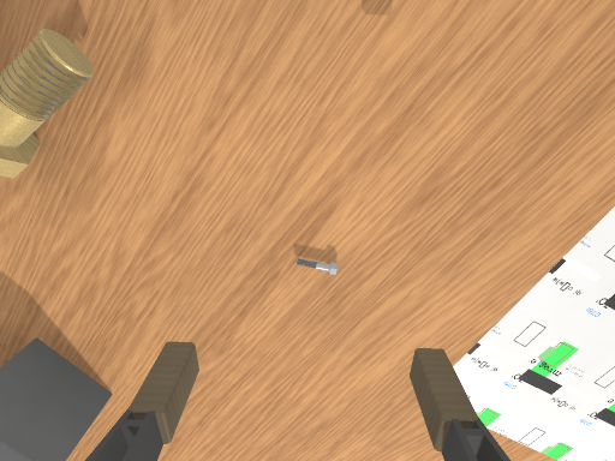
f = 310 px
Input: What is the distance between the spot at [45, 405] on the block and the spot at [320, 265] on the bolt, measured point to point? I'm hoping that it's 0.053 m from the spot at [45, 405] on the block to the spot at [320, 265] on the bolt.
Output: approximately 0.18 m
